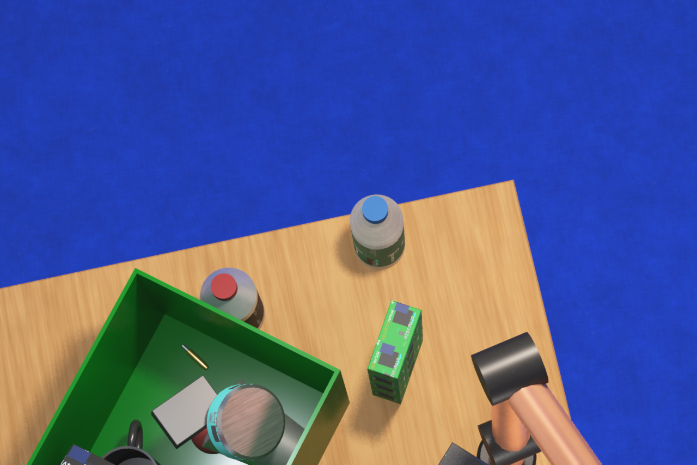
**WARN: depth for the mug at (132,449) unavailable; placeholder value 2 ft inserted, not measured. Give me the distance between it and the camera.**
approximately 7.1 ft

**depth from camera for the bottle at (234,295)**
approximately 7 ft

